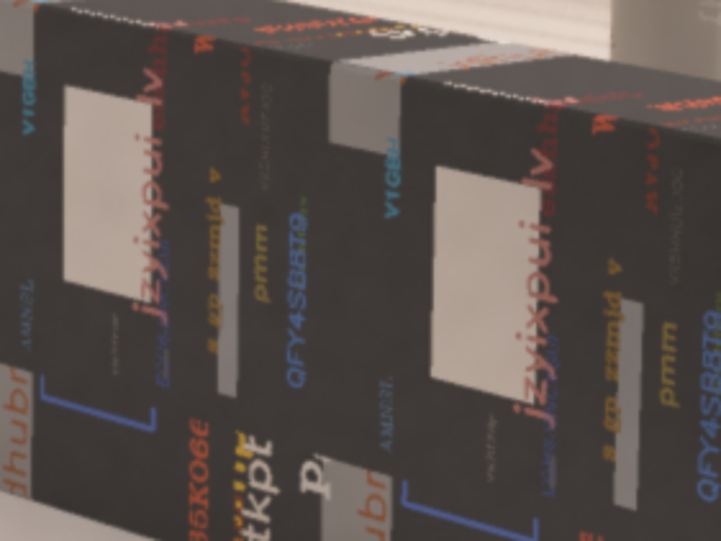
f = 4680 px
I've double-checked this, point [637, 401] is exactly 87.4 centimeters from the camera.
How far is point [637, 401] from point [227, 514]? 12.7 centimeters
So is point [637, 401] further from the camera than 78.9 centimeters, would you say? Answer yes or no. yes
